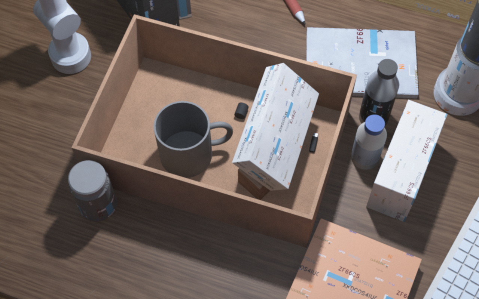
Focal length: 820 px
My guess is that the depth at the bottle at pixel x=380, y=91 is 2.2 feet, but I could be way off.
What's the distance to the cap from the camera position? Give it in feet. about 4.6 feet
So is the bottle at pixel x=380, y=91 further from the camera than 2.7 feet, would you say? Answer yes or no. yes
